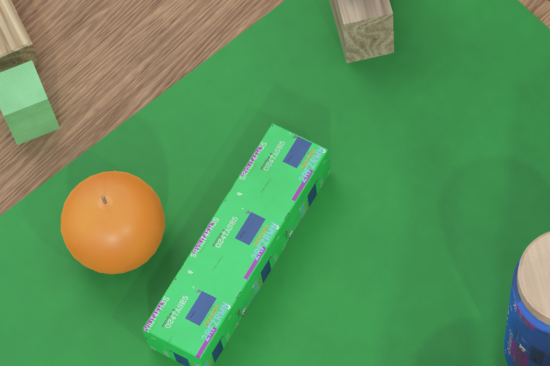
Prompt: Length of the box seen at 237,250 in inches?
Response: 7.1 in

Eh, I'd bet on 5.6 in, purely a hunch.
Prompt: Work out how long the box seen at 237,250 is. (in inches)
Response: 7.1 in

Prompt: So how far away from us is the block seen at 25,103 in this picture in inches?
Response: 47 in

